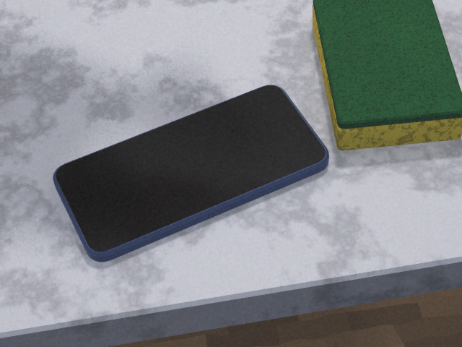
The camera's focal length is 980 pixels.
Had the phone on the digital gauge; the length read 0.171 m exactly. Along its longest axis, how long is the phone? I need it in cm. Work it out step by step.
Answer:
Actual size ≈ 17.1 cm (given)
So the length is 17.1 cm.
